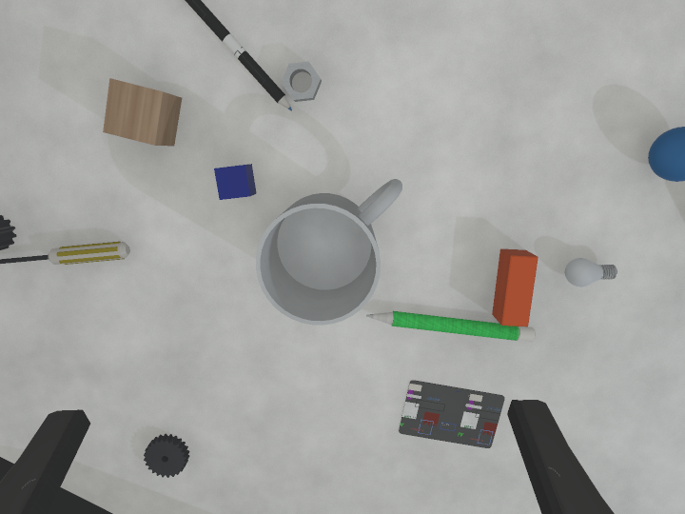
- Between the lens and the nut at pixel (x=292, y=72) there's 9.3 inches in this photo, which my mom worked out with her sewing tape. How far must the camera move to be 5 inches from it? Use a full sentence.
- That would be 4.3 inches.
